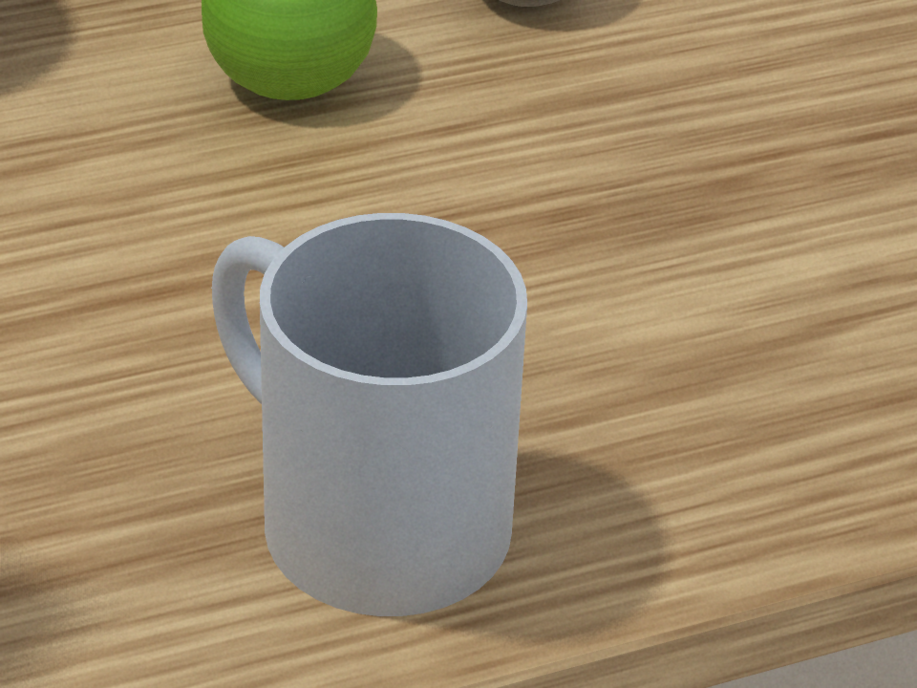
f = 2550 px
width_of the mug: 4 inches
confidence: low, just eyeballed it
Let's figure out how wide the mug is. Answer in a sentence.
Measured across, the mug comes to 3 inches.
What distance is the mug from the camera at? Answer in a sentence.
Seen from the camera, the mug lies at a depth of 27.7 inches.
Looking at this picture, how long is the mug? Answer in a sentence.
The span of the mug along its longest direction is 4.6 inches.
